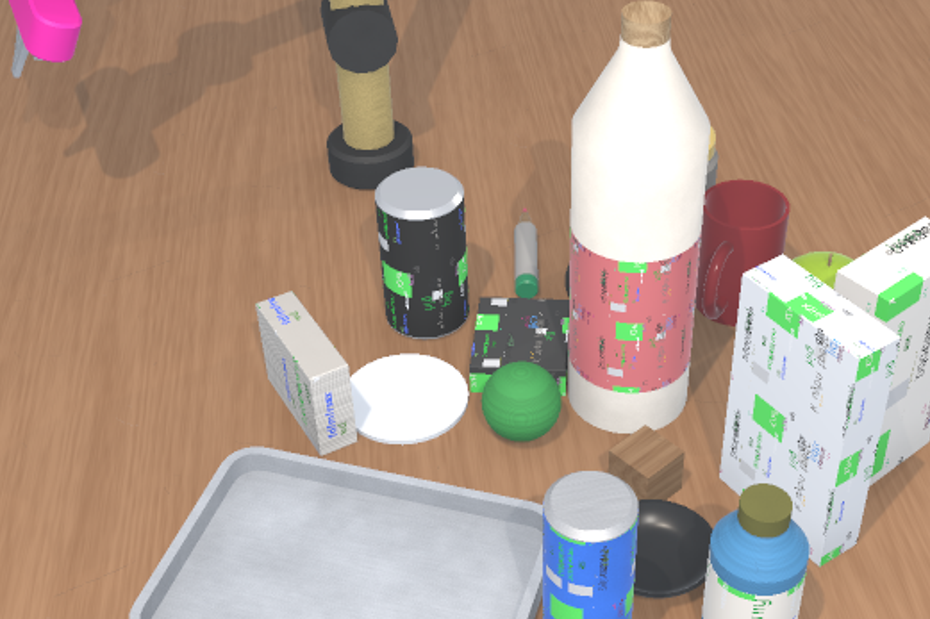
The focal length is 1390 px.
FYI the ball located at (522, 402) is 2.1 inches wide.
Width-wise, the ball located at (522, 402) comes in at 2.1 inches.
